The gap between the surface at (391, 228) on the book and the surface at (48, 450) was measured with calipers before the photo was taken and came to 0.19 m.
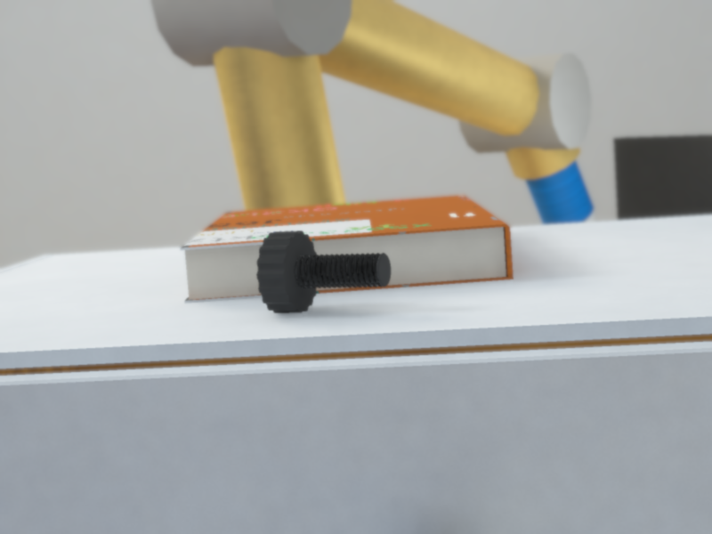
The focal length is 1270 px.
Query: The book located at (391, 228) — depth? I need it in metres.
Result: The depth is 0.56 m.
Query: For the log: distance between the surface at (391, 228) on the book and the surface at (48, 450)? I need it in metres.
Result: I'll go with the given 0.19 m.
